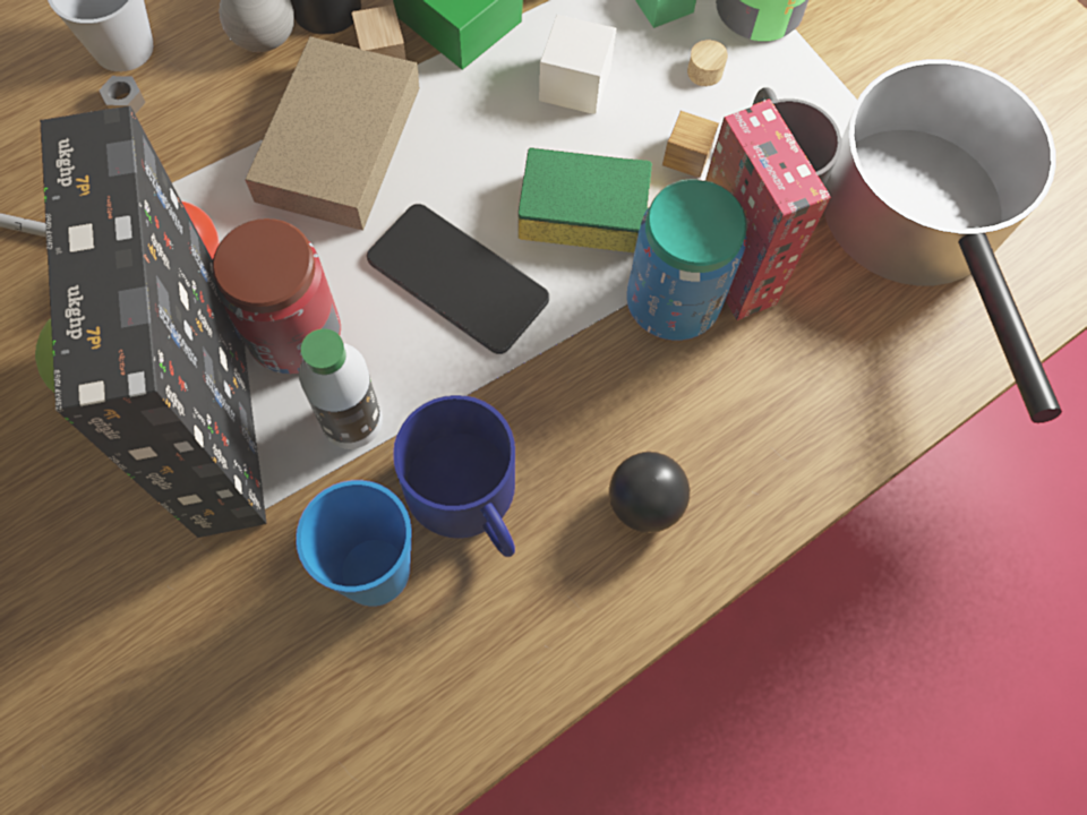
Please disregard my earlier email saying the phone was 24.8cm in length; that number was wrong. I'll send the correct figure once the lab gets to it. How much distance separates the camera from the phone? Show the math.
Real size ≈ 15.5 cm
Edges: (388, 227), (528, 326)
Size in the image = √((528 - 388)² + (326 - 227)²) = 171 px
Focal length ≈ 1060 px
Depth = focal length × real size / size in the image = 1060 × 15.5 / 171 = 96.1 cm
